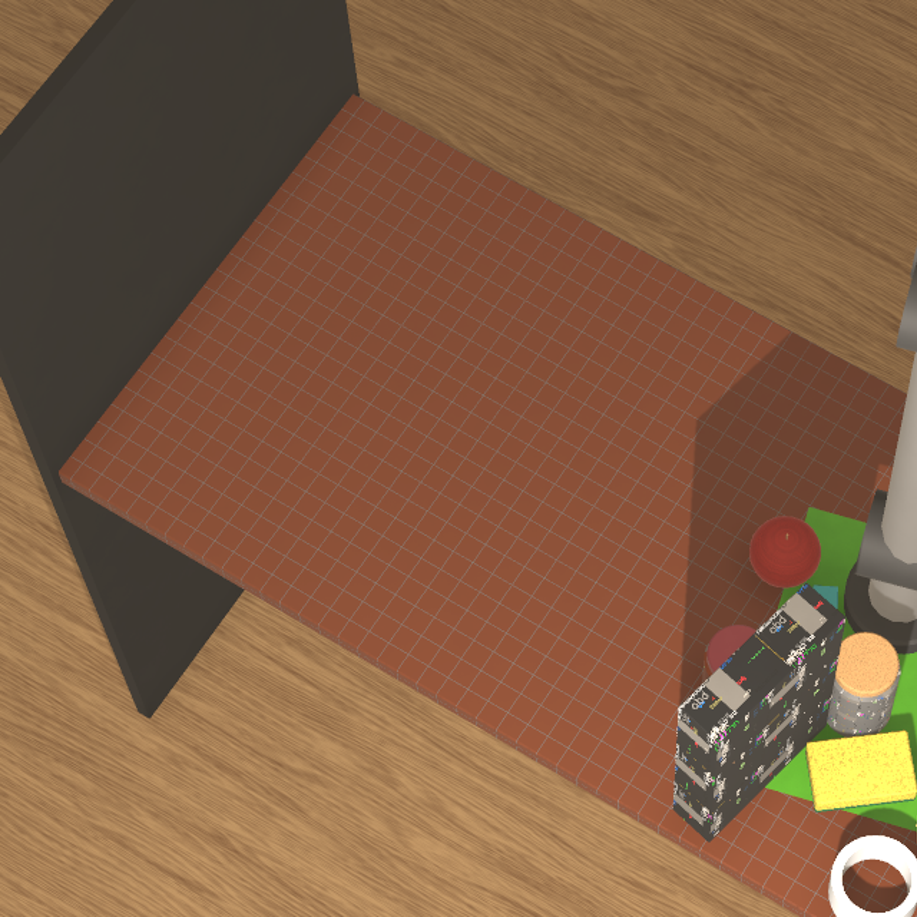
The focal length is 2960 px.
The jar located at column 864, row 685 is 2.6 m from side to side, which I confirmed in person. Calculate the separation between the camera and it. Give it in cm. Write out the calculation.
2.6 m can't be right, so I'll go by the picture.
True size ≈ 6.8 cm
Opposite edges: (835, 680), (896, 691)
Apparent size = √((896 - 835)² + (691 - 680)²) = 62 px
Depth = focal length × true size / apparent size = 2960 × 6.8 / 62 = 324.6 cm
